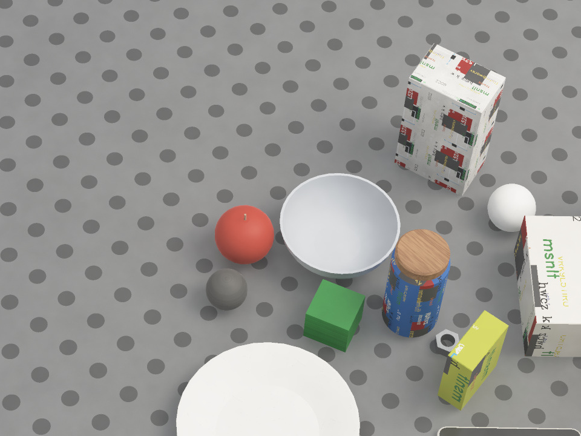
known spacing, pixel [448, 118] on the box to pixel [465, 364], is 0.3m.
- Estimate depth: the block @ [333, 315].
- 1.84m
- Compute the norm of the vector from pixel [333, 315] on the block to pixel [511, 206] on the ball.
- 0.26m
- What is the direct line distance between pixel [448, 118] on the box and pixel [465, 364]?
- 0.3m
